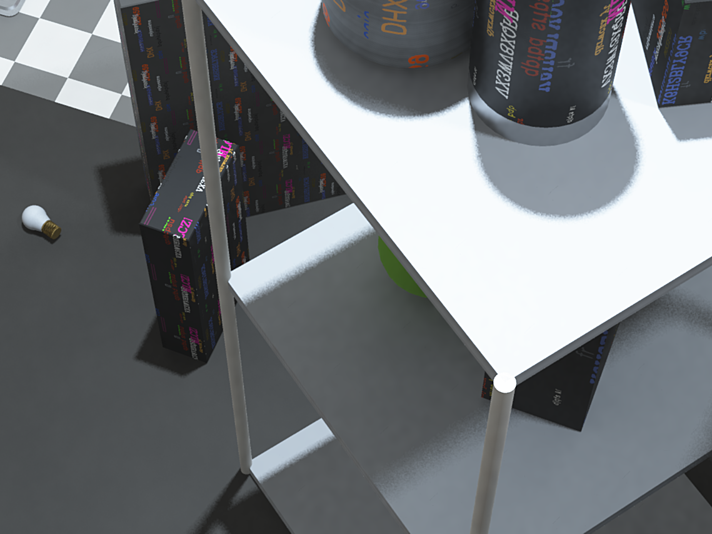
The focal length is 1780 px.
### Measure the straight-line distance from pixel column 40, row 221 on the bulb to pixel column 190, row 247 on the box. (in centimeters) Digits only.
24.6

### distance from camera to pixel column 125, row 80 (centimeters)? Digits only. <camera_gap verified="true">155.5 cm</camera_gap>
155.5

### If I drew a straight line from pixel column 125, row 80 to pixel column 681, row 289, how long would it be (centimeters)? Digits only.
62.7

